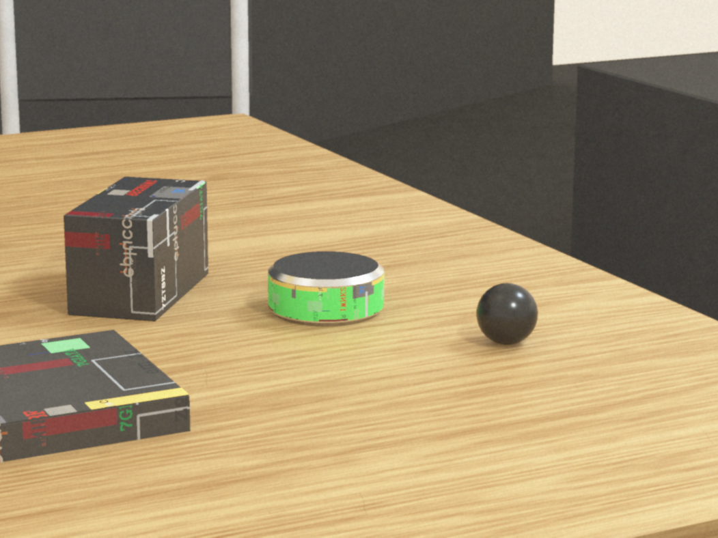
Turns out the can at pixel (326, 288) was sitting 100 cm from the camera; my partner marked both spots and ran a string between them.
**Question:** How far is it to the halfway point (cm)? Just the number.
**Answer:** 50

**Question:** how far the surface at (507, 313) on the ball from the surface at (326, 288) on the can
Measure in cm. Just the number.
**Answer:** 10.6

